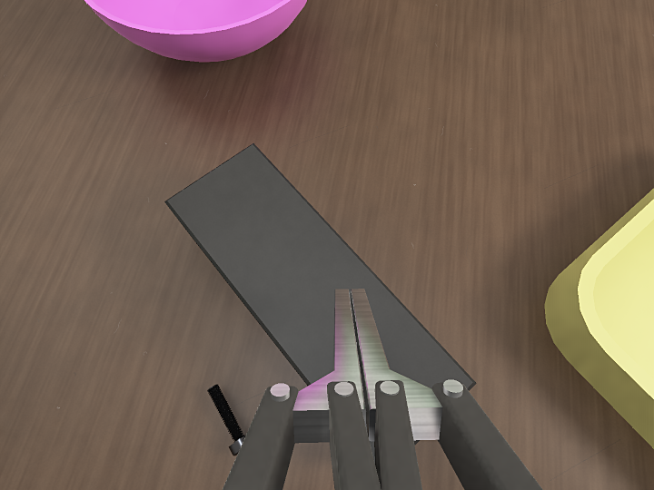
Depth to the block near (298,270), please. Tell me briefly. The depth is 18.1 cm.
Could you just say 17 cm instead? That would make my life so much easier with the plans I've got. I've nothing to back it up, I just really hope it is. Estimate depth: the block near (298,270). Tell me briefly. Around 18.1 cm.
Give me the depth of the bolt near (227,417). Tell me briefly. The depth is 19.1 cm.
